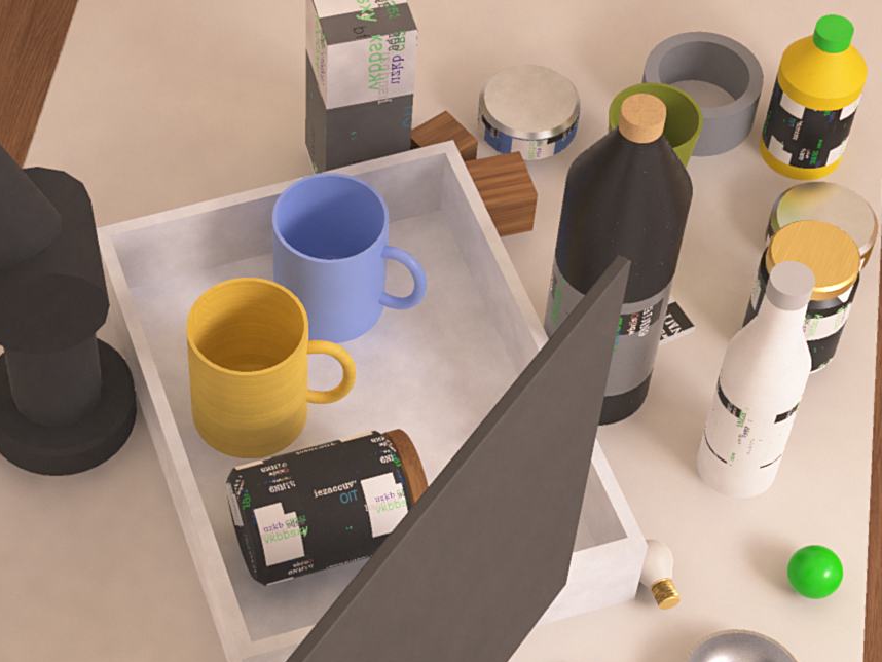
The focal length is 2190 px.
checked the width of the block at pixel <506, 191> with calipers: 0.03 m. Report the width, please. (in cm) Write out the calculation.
Actual span = 3.0 cm (given)
No estimate is needed, so the answer is 3.0 cm.
